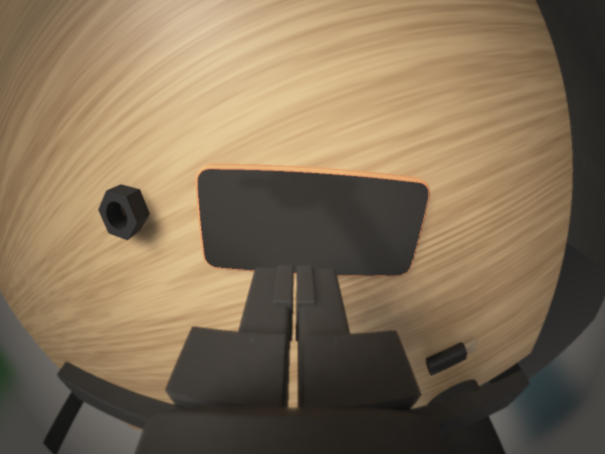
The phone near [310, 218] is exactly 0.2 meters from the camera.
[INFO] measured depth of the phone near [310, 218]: 0.2 meters
